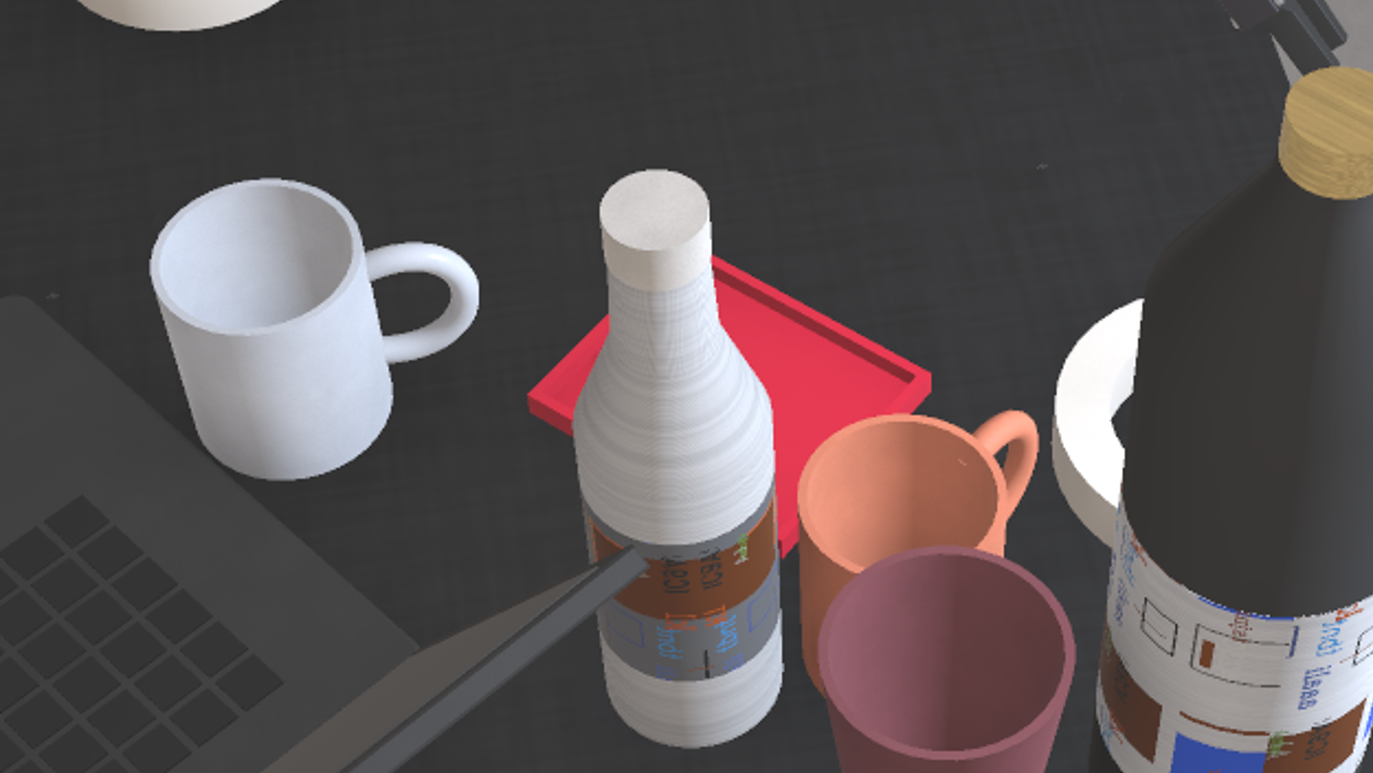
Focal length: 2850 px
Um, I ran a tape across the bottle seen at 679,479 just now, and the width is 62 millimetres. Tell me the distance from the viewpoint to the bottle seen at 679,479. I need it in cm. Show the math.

Real size = 6.2 cm (given)
Edges: (579, 462), (773, 453)
Size in pixels = √((773 − 579)² + (462 − 453)²) = 194 px
Depth = focal length × real size ÷ size in pixels = 2850 × 6.2 ÷ 194 = 91.1 cm
